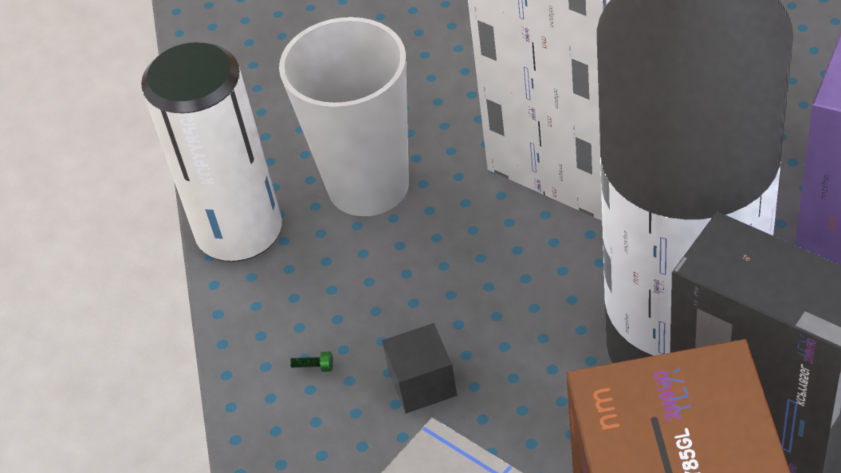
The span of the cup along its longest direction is 117 millimetres.
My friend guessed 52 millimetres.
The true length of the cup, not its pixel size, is 117 millimetres.
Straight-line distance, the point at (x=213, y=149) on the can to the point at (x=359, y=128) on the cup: 82 millimetres.
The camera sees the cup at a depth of 884 millimetres.
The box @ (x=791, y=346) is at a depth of 680 millimetres.
